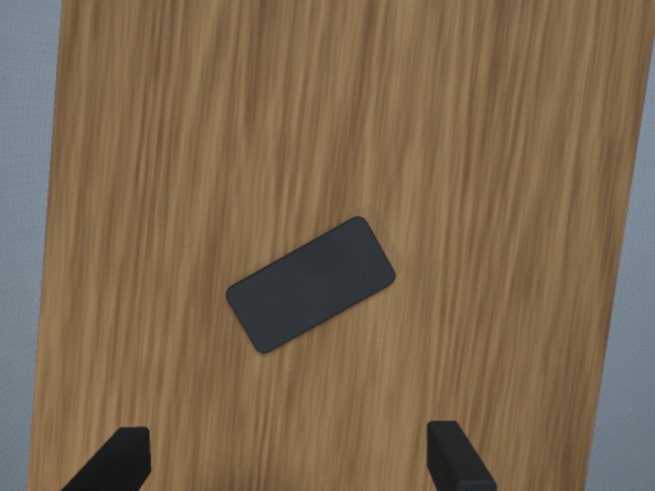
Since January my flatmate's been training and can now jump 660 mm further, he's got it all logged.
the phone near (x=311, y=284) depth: 387 mm
